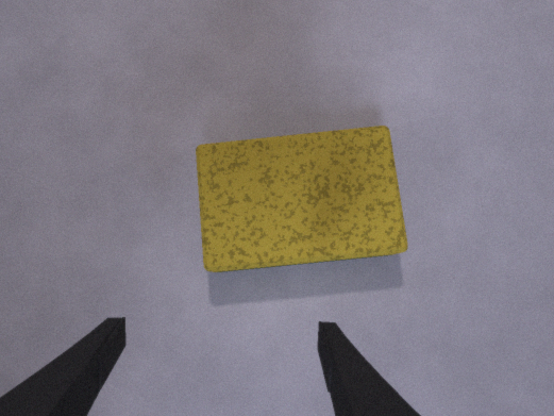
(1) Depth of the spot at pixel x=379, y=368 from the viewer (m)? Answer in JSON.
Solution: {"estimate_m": 0.216}
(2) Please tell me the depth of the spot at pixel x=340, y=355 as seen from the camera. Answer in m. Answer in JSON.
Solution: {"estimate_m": 0.125}
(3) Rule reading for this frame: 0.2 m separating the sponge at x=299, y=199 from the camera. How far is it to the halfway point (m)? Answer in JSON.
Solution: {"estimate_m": 0.1}
